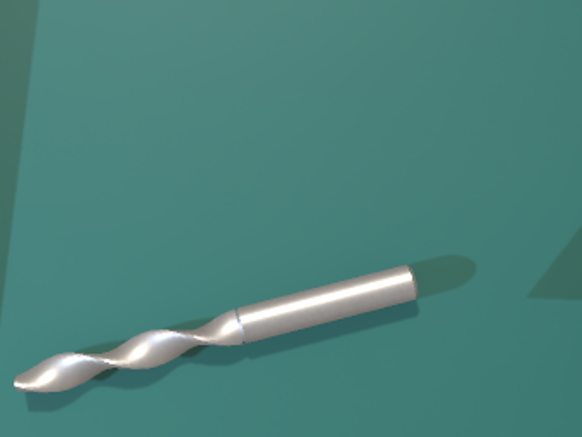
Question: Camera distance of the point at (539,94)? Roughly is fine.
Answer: about 18 cm

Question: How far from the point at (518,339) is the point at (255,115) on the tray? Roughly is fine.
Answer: about 6 cm

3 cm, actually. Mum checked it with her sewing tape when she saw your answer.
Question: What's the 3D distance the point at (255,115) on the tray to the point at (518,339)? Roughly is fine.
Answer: 3 cm

